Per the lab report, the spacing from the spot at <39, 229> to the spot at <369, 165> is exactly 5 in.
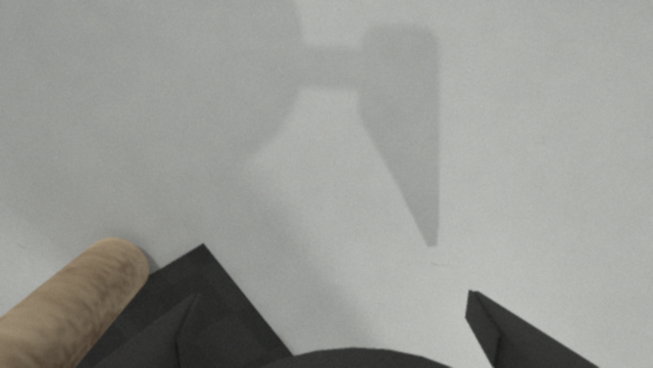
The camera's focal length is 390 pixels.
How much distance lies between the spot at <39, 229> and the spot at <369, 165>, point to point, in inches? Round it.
5 in.
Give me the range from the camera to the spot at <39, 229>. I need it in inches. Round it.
About 6 in.
